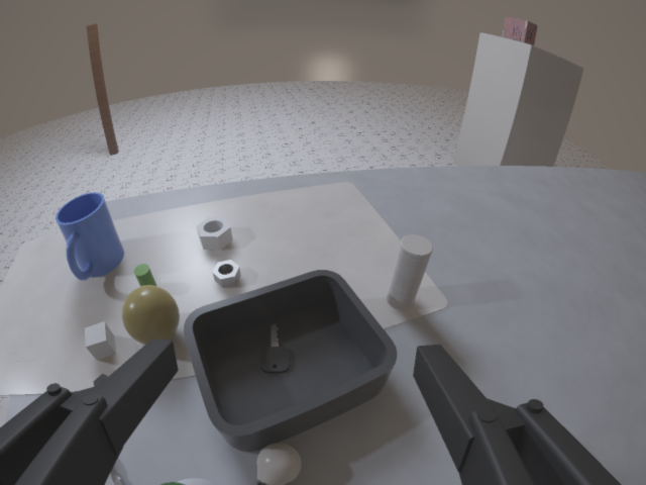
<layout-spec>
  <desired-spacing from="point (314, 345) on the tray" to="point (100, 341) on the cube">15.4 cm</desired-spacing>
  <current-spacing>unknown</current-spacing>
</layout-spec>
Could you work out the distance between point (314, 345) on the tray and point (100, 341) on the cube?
19.6 cm
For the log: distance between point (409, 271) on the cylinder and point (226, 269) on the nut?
19 cm
